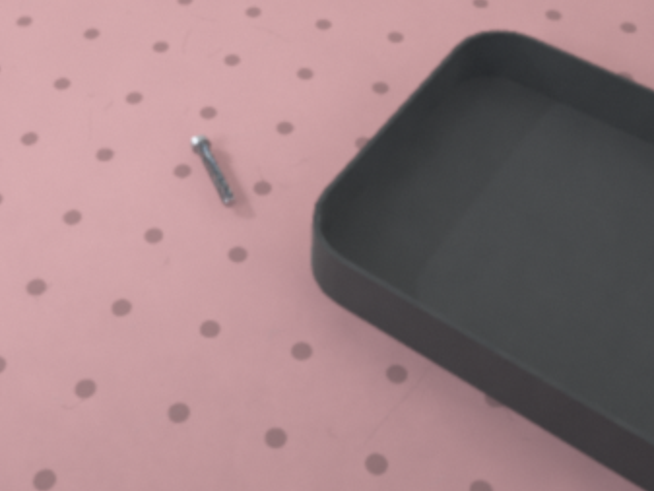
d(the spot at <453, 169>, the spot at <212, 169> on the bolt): 11 cm
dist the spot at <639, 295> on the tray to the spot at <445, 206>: 9 cm
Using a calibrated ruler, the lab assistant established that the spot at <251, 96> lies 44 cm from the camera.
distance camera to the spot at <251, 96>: 44 cm
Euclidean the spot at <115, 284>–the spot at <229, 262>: 5 cm
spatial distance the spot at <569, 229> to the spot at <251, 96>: 16 cm
